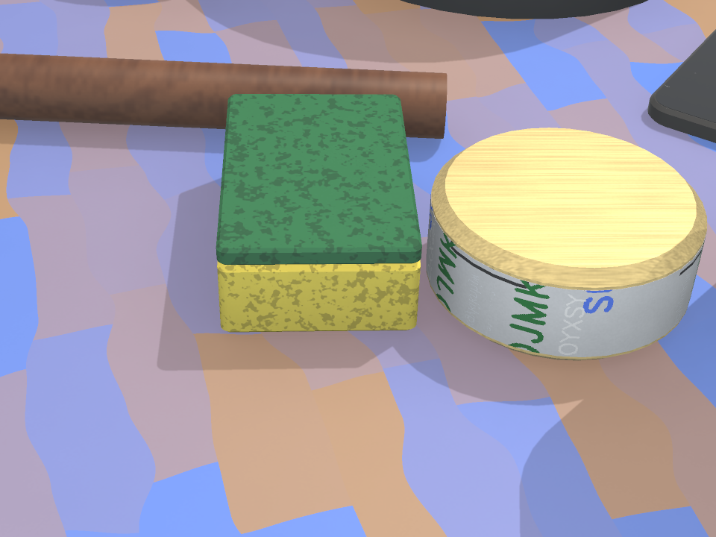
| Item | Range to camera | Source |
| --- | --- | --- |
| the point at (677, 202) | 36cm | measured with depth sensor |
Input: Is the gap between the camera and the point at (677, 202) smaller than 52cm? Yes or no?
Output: yes
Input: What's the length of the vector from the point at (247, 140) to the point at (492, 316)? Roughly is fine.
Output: A string stretched from the point at (247, 140) to the point at (492, 316) would measure 10cm.
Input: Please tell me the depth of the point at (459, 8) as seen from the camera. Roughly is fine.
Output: The range from the camera to the point at (459, 8) is 54cm.
